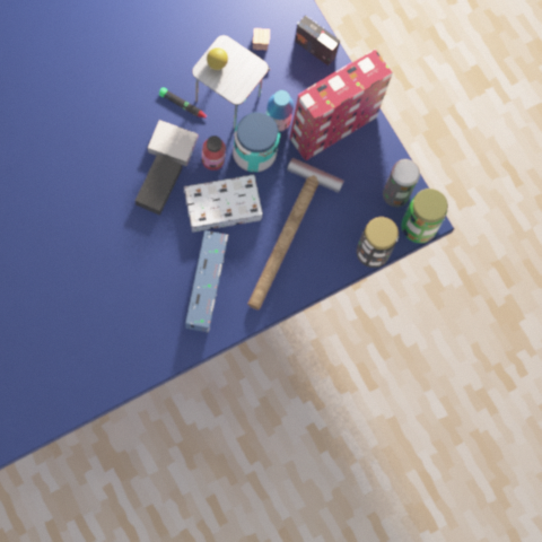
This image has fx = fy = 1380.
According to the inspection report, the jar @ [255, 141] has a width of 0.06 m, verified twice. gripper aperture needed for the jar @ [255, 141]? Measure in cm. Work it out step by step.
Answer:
Actual size = 6.0 cm, as given
Answer: 6.0 cm
